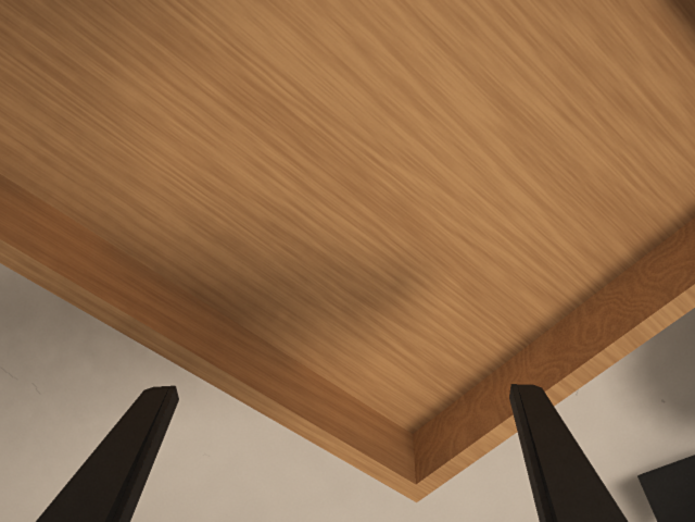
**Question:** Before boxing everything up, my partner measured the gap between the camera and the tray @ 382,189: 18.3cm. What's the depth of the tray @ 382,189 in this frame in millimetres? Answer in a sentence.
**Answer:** The range from the camera to the tray @ 382,189 is 183 mm.

